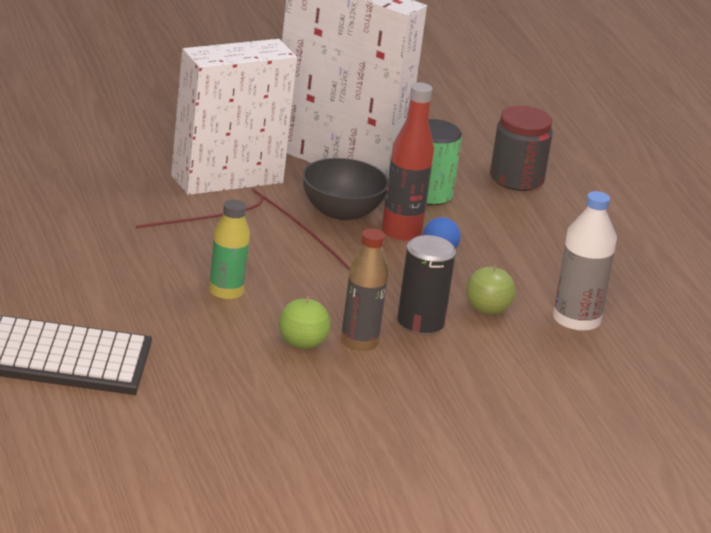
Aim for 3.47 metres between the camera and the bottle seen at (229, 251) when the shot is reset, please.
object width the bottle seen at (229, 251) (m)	0.05
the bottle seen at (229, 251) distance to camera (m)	3.5
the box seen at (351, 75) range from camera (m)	3.81
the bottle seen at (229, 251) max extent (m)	0.14
